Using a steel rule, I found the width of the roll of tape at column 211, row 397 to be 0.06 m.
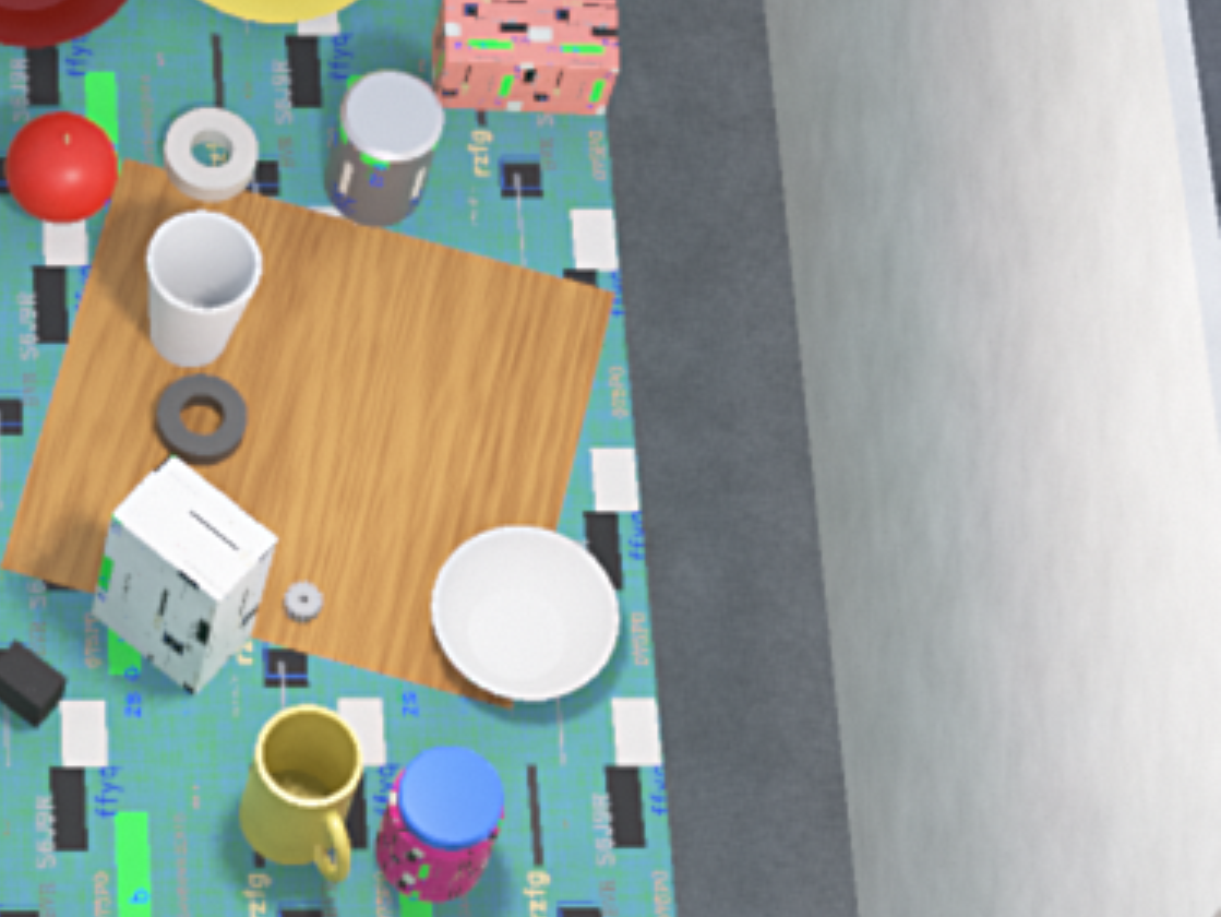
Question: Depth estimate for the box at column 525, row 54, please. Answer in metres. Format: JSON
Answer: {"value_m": 3.89}

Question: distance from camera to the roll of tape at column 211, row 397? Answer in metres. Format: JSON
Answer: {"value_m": 3.81}

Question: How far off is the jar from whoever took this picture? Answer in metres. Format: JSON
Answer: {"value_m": 3.59}

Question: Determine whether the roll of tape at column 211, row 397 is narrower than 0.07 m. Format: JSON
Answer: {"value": true}

